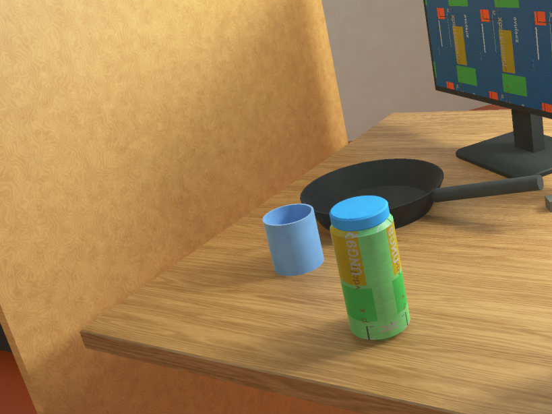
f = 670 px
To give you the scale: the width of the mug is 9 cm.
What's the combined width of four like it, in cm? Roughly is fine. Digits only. 36
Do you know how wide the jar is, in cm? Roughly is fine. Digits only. 8
